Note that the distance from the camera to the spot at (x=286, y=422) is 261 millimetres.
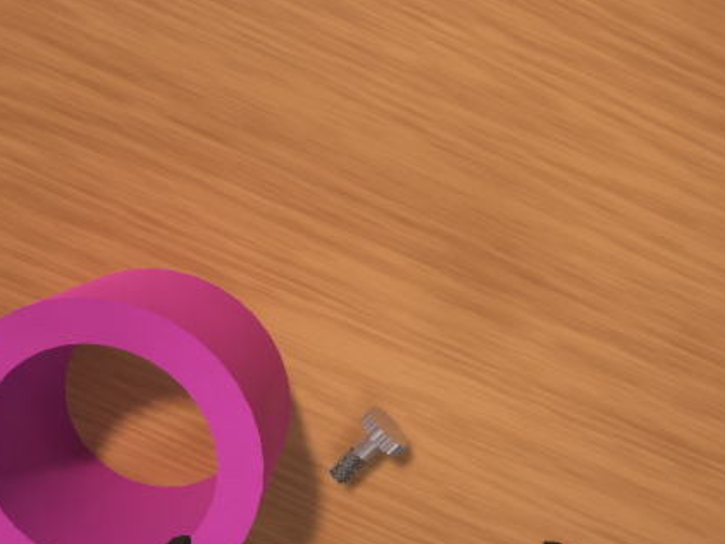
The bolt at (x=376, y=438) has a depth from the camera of 246 millimetres.
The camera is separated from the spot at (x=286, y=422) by 261 millimetres.
